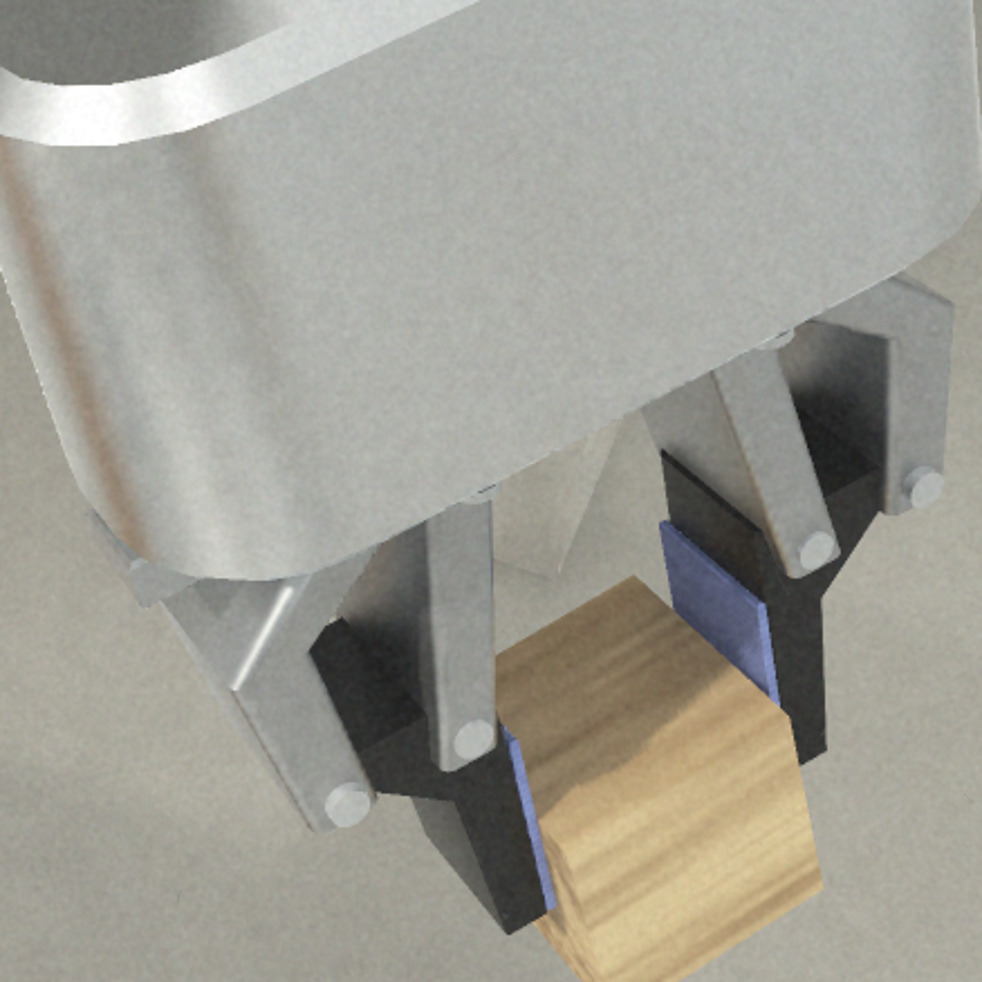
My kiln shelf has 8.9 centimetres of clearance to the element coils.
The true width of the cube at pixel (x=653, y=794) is 3.1 centimetres.
